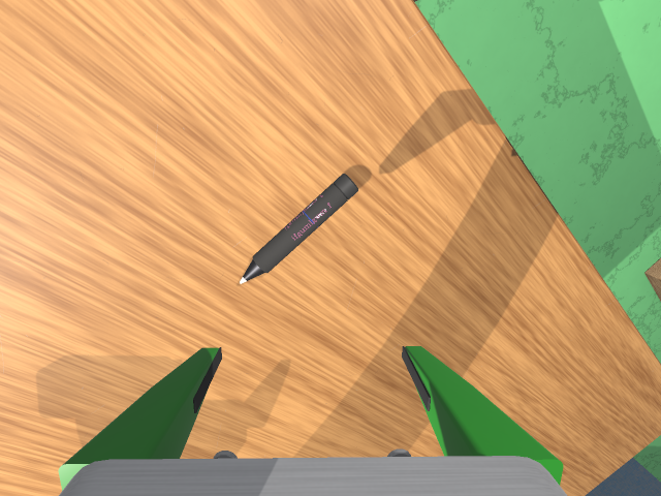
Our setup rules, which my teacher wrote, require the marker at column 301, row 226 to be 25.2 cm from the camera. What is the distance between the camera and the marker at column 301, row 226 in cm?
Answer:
approximately 23 centimeters
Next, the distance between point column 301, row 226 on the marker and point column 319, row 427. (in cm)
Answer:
approximately 21.1 centimeters
